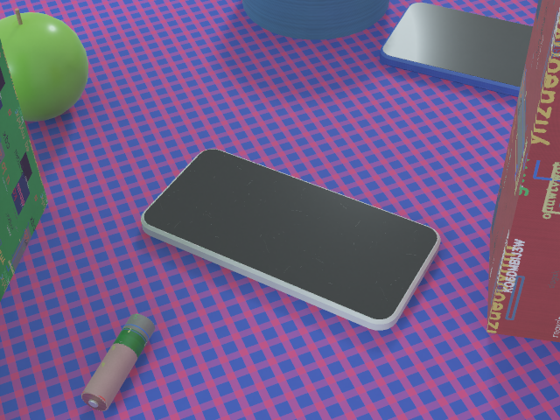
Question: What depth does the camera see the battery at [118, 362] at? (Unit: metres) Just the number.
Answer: 0.424

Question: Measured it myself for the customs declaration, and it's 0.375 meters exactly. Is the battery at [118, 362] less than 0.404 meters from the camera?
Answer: Yep.

